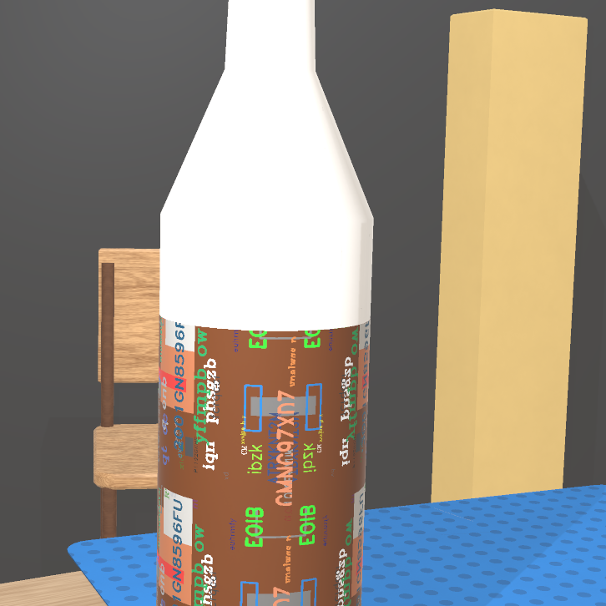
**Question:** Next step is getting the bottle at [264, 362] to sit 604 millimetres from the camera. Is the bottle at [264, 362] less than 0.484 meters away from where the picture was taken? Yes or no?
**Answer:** Yes

